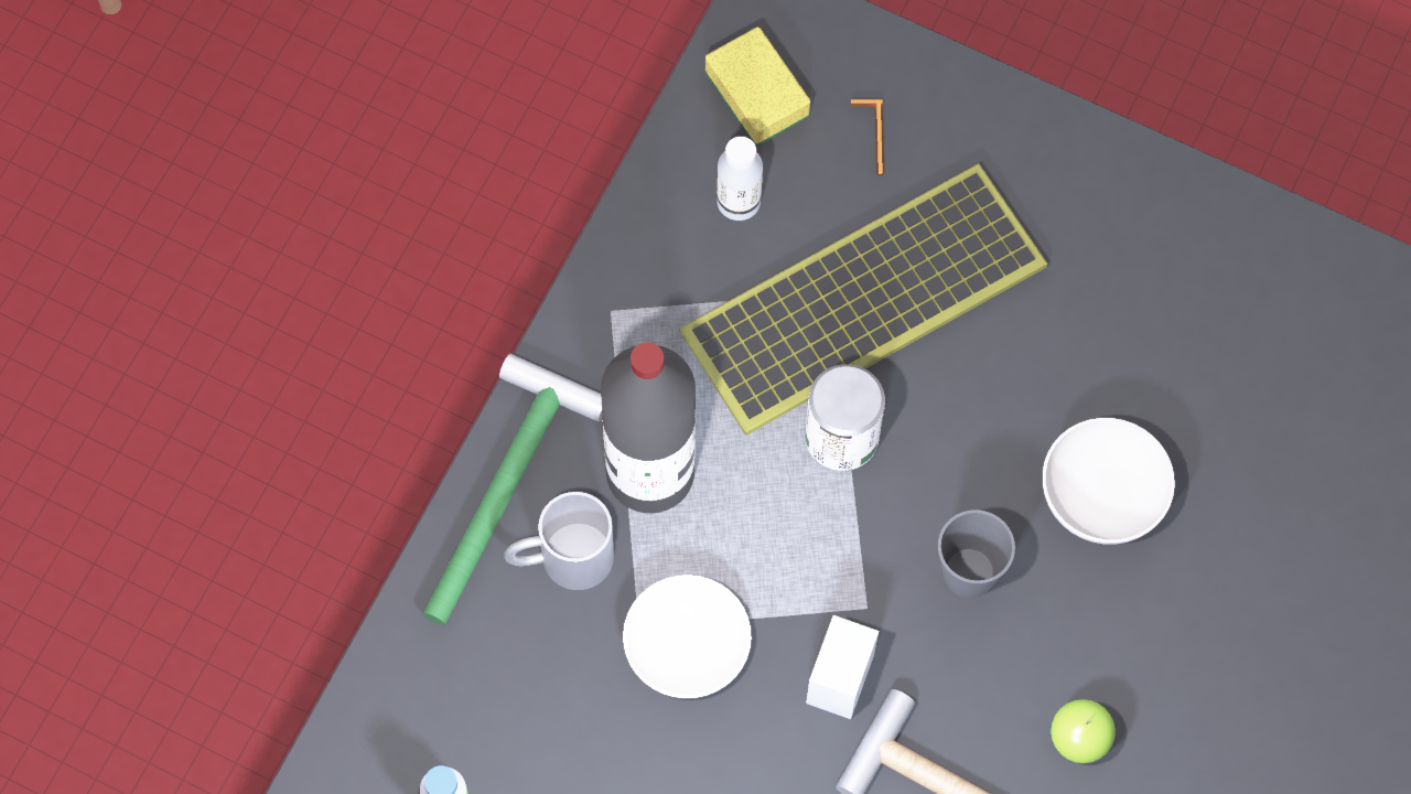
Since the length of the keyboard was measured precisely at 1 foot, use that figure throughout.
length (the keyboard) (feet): 1
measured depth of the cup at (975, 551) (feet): 9
